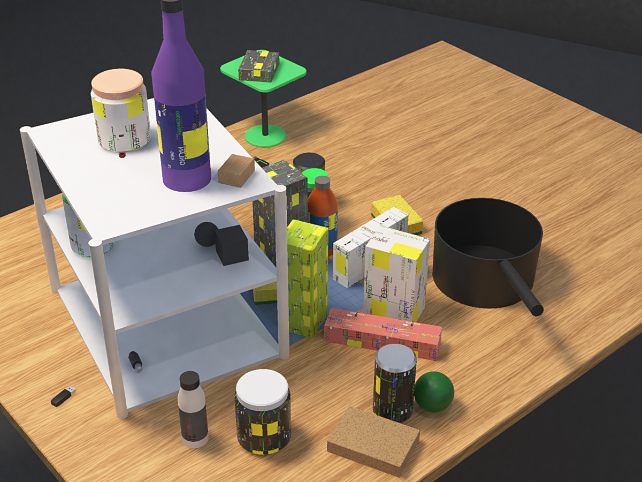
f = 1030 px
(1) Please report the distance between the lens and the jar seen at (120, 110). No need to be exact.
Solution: 1.6 metres
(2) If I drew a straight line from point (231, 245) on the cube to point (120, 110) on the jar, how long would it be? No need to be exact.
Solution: 0.3 metres
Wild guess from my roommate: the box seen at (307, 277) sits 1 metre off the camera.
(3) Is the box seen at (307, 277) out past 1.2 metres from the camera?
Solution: yes
